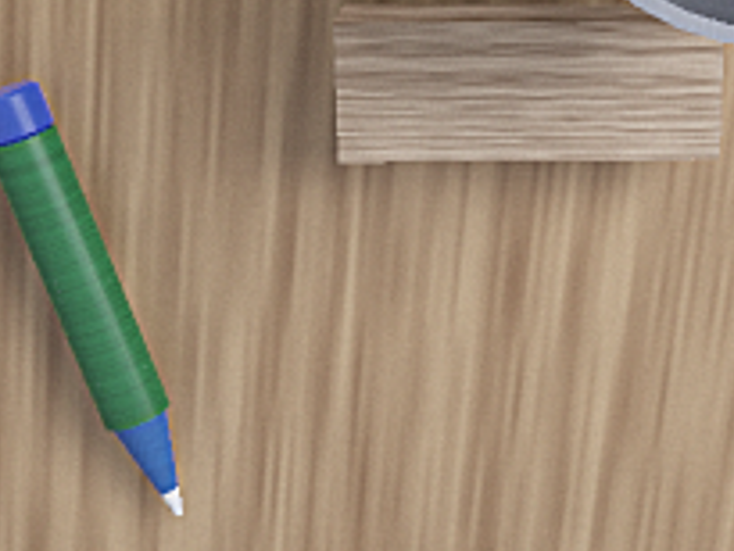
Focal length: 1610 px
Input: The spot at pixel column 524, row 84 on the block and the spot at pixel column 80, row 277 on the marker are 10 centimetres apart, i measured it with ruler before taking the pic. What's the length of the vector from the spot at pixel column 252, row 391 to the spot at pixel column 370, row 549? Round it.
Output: 5 centimetres.
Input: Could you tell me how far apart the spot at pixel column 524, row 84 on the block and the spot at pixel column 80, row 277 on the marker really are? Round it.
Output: 10 centimetres.
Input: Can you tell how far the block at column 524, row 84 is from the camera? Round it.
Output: 31 centimetres.
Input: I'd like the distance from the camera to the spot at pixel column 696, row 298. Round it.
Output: 35 centimetres.
